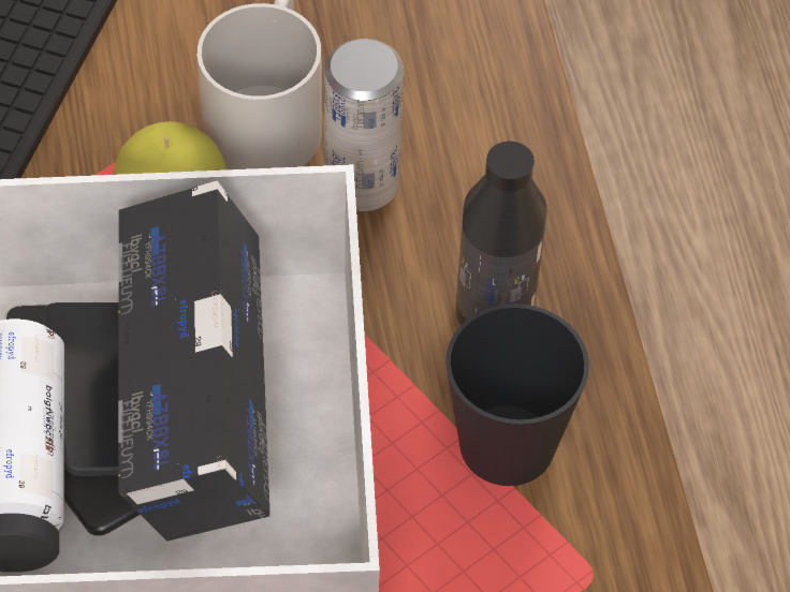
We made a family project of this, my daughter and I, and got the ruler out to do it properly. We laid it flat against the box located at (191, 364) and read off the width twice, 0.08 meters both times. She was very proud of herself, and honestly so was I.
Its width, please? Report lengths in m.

0.08 meters

